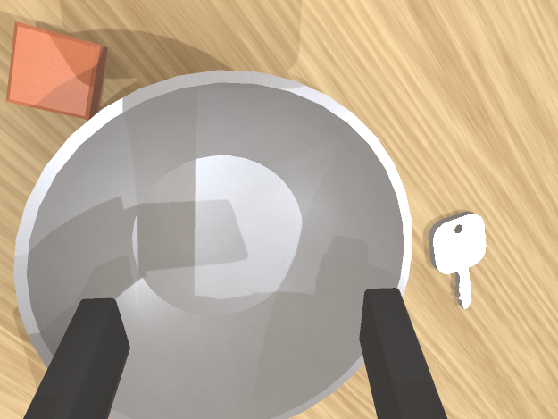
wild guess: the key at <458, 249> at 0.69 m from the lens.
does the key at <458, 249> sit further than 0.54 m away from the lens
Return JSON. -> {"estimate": false}
